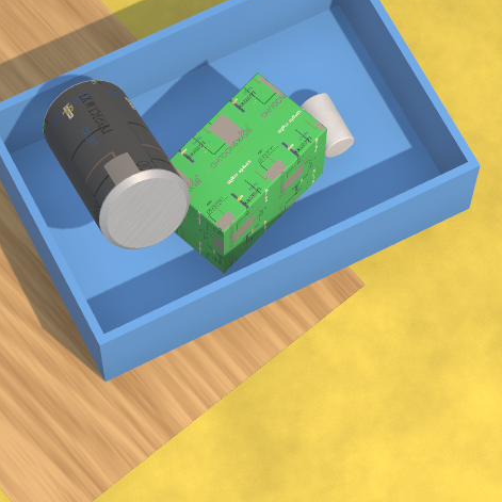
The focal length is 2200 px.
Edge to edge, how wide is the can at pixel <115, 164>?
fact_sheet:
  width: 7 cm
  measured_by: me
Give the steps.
Actual span ≈ 7.0 cm (as stated)
Answer: 7.0 cm
